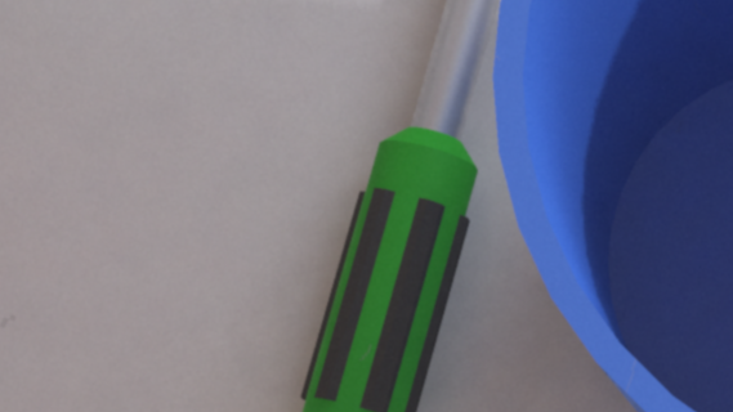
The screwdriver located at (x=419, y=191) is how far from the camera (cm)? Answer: 38.5 centimetres
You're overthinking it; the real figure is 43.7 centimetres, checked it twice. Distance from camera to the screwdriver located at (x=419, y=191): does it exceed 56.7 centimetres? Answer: no
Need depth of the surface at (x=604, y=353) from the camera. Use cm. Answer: 32.1 centimetres
